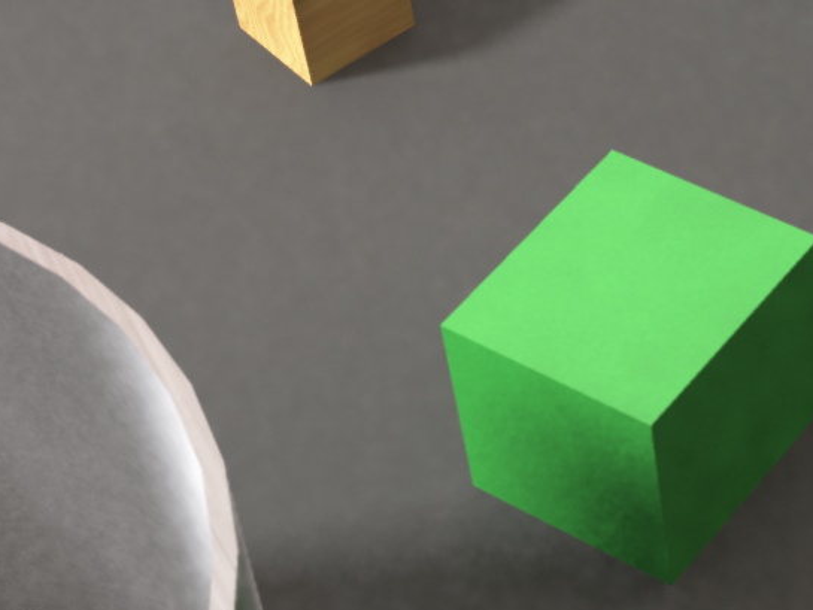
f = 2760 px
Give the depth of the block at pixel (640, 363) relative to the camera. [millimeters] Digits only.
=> 426
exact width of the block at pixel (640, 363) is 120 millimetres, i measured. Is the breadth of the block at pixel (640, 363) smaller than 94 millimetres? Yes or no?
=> no
